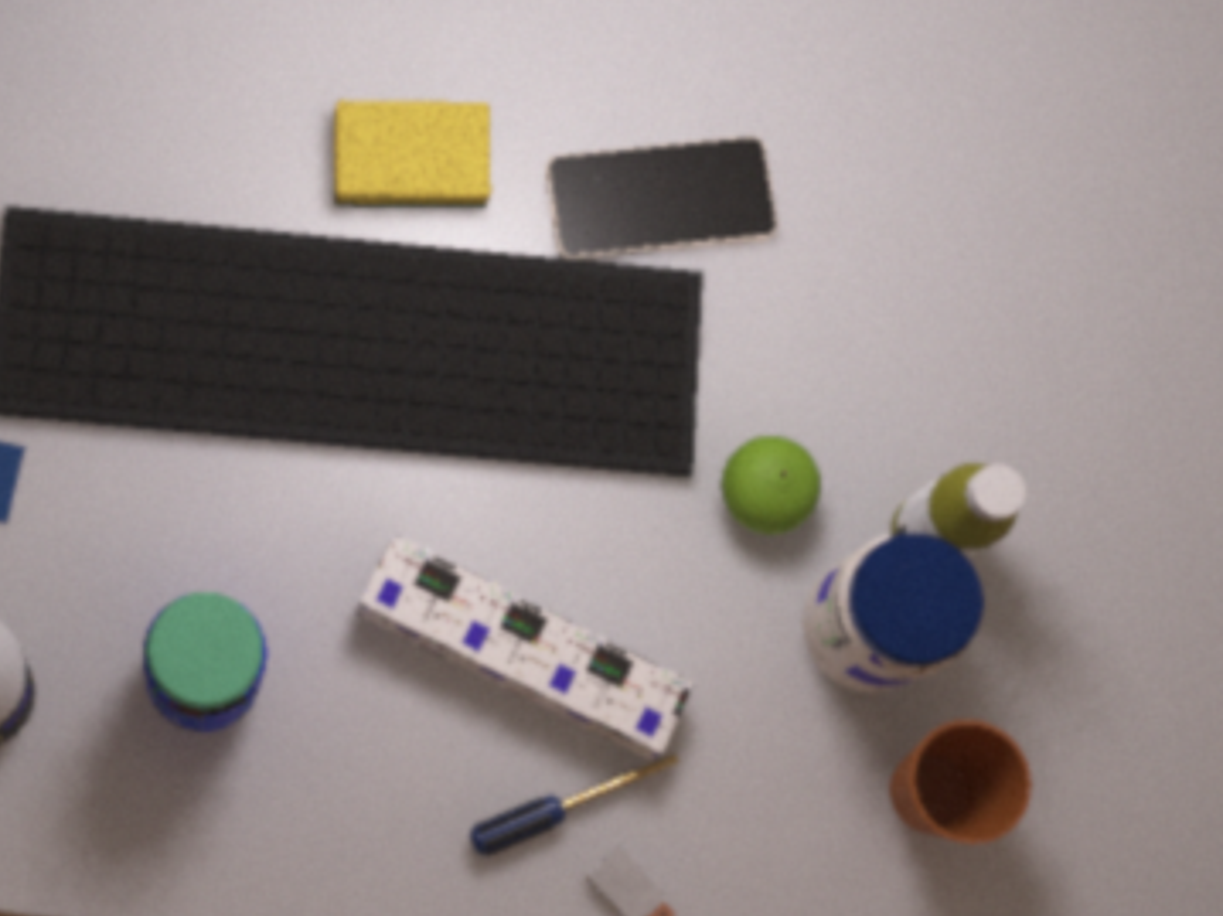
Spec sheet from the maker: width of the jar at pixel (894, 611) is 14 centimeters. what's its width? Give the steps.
True size: about 14.0 cm (your figure)
So the width is 14.0 cm.
